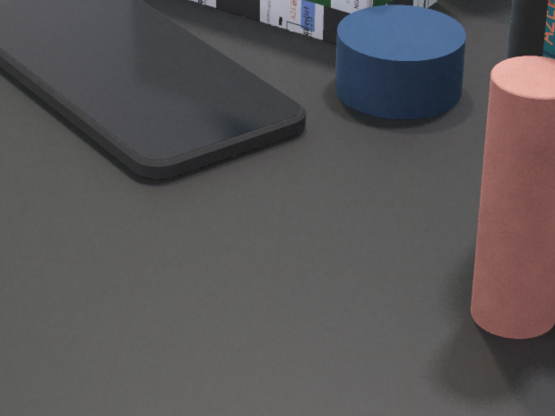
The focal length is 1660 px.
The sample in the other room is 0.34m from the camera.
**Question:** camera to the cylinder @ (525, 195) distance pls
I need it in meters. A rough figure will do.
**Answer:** The cylinder @ (525, 195) sits about 0.49m away.

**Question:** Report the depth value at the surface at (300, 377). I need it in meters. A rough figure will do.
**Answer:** It's roughly 0.5m from the lens.

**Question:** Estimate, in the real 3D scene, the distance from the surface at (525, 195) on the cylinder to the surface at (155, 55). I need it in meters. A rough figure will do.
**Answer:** Estimated: 0.22m.

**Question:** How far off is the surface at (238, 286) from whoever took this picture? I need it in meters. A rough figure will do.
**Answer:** 0.54m from the camera.

